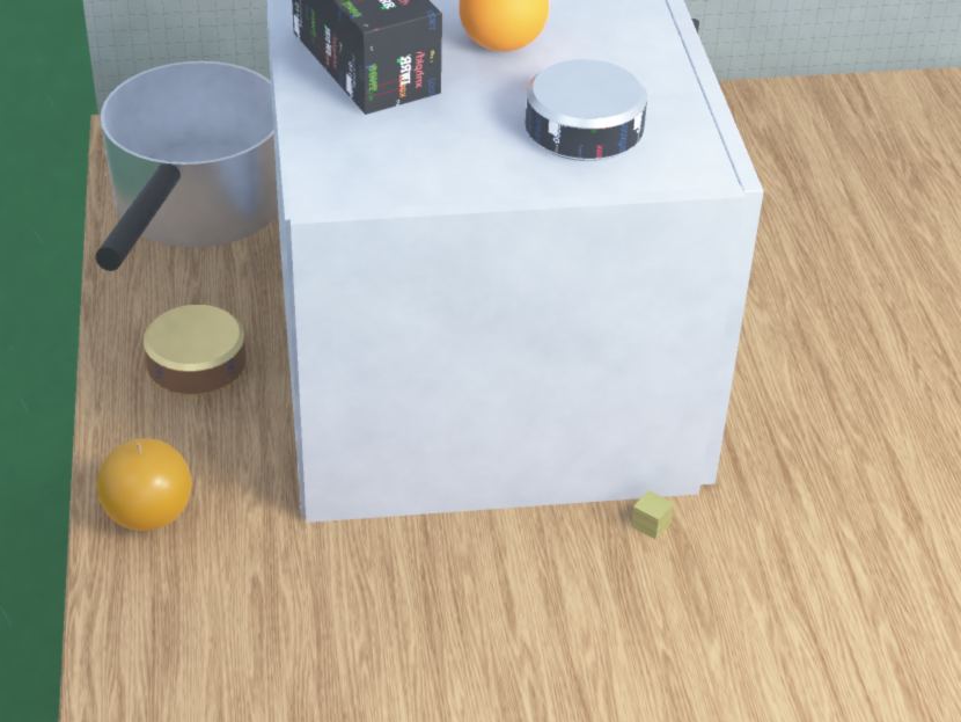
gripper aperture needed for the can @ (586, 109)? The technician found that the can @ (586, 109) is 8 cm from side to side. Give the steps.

Physical span = 8.0 cm (given)
No estimate is needed, so the answer is 8.0 cm.
